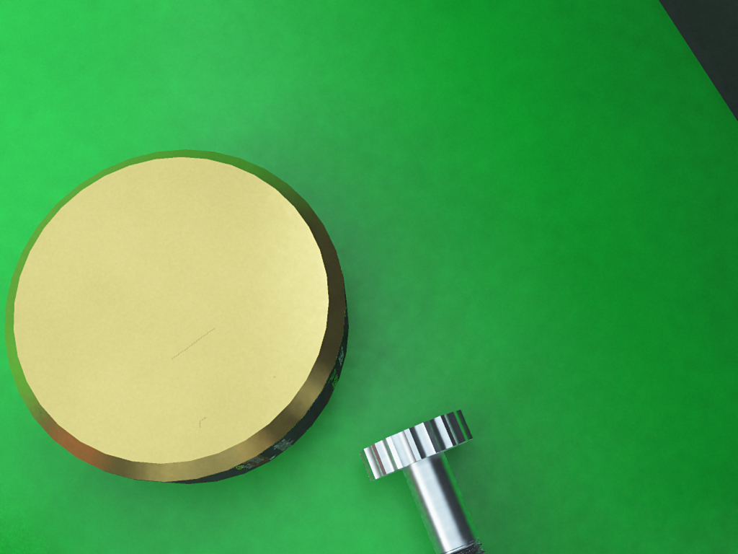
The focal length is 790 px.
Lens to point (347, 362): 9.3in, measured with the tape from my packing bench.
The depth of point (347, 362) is 9.3in.
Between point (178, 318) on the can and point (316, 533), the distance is 2.9in.
